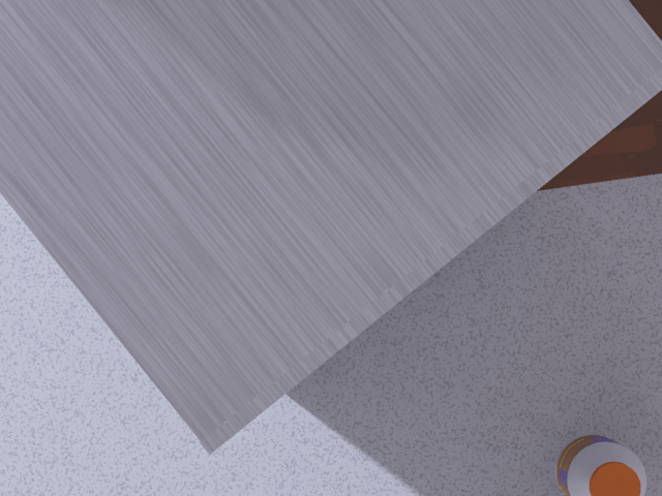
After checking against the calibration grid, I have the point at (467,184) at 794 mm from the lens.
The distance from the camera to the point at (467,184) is 794 mm.
